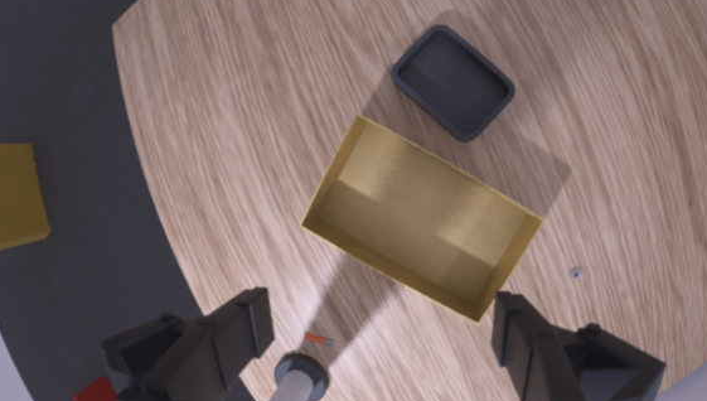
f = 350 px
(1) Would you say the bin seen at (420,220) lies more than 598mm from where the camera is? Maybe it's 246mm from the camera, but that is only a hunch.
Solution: No.
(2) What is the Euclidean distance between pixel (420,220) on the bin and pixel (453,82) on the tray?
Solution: 188mm.
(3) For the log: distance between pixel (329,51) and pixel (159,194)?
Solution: 371mm.
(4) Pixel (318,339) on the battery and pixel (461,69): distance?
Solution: 436mm.
